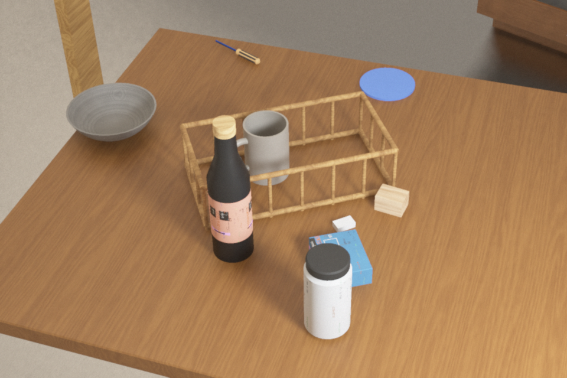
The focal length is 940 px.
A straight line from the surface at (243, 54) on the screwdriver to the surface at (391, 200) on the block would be 1.6 feet long.
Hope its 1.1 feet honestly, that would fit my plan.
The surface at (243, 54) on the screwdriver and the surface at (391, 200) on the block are 1.6 feet apart.
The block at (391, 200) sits 4.7 feet from the camera.
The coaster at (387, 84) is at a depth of 5.6 feet.
